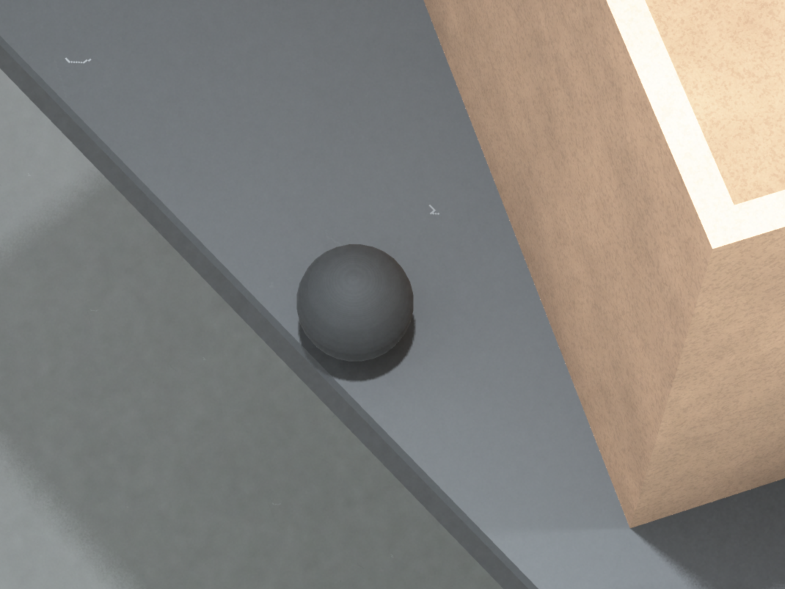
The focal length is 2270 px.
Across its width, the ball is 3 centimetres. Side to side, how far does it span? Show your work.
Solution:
Actual span ≈ 3.0 cm (from the question)
No estimate is needed, so the answer is 3.0 cm.
